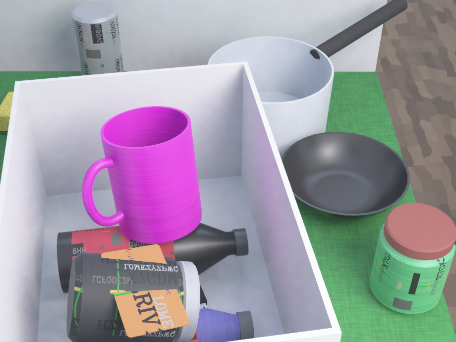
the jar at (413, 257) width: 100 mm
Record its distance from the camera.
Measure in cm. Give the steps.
Actual size = 10.0 cm (given)
Edges: (377, 247), (448, 269)
Size in pixels = √((448 − 377)² + (269 − 247)²) = 74 px
Focal length ≈ 670 px
Depth = focal length × actual size ÷ size in pixels = 670 × 10.0 ÷ 74 = 90.5 cm
